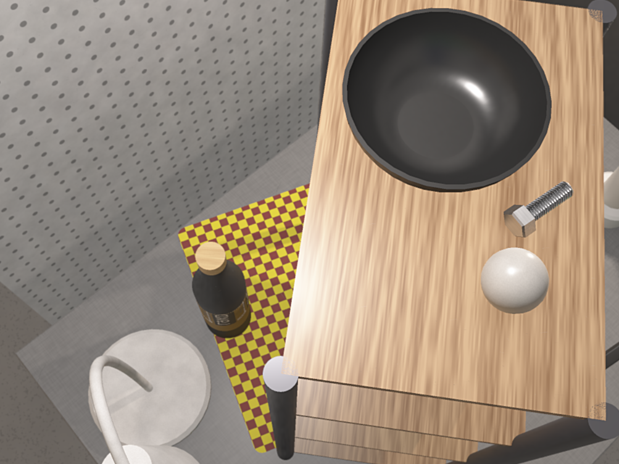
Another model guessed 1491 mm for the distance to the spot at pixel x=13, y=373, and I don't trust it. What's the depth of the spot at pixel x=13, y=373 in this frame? 1802 mm.
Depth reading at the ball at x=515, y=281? 428 mm.
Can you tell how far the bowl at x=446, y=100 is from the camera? 511 mm.
